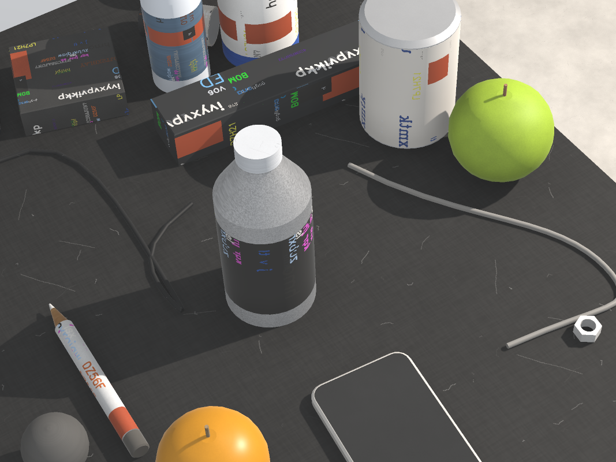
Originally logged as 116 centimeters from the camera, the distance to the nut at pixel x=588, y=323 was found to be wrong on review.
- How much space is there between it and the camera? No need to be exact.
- 91 centimeters
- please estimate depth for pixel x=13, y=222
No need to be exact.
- 99 centimeters
